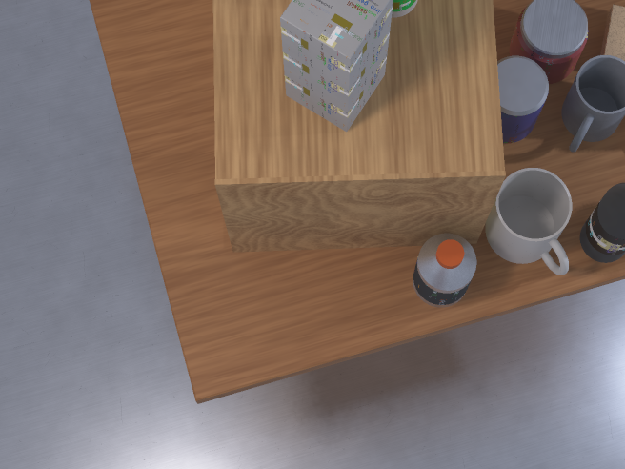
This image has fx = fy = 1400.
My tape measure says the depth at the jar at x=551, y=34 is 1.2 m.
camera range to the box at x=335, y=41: 0.9 m
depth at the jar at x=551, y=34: 1.2 m
